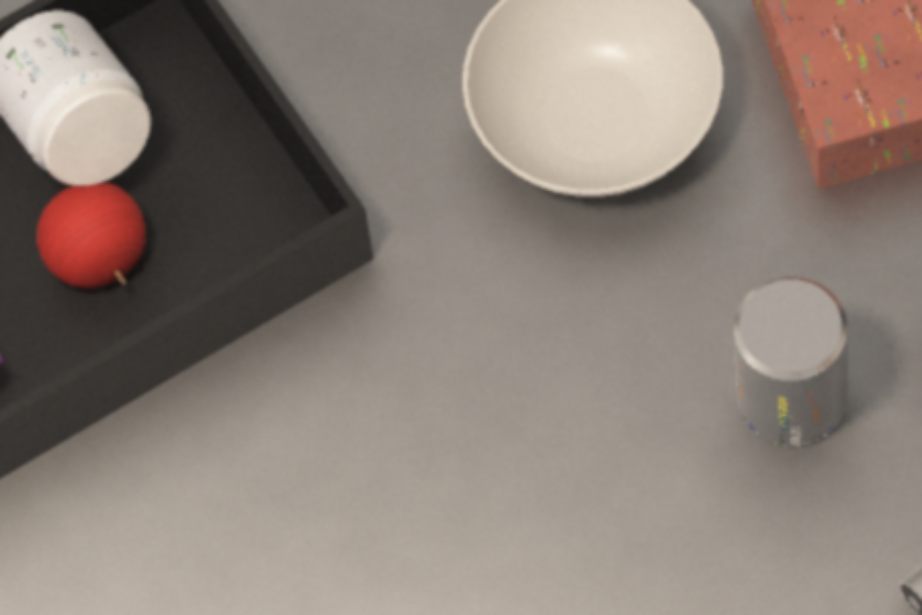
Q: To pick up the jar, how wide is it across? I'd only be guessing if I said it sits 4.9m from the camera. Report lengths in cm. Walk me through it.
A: Depth ~ 382.9 cm
Edges: (19, 136), (118, 59)
Size in pixels = sqrt((118 - 19)**2 + (136 - 59)**2) = 125 px
Focal length ~ 5790 px
True size = depth * size in pixels / focal length = 382.9 * 125 / 5790 = 8.3 cm
